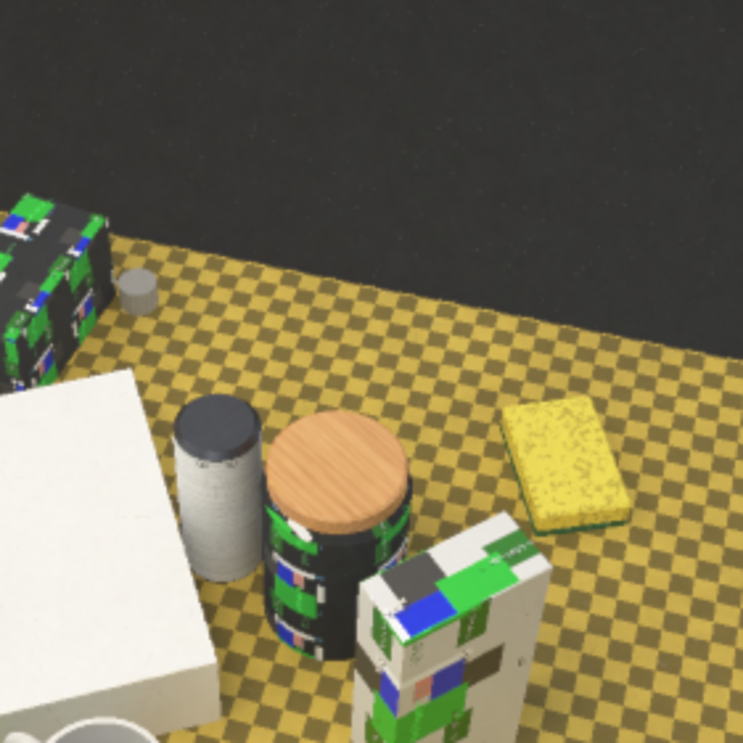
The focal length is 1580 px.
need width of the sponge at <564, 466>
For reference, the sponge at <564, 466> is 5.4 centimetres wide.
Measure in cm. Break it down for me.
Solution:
Real size = 5.4 cm (given)
There's nothing to calculate: the width is 5.4 cm.
